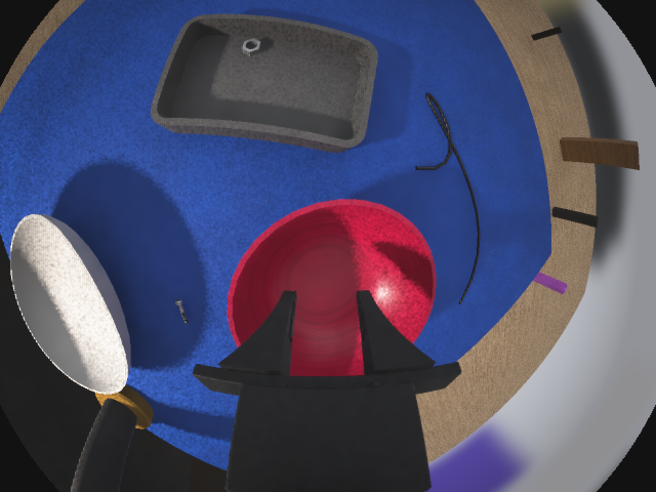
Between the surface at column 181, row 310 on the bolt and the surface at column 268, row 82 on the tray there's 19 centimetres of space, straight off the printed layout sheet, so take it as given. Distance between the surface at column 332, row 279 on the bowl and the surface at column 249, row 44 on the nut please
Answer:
Approximately 20.1 centimetres.
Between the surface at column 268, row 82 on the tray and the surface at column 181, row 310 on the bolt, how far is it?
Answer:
19 centimetres.
